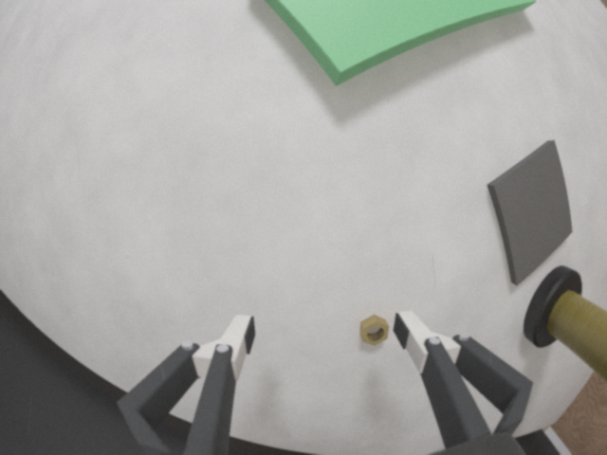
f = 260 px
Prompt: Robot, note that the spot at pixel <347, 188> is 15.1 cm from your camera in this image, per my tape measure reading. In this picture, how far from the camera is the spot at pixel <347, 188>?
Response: 15.1 cm

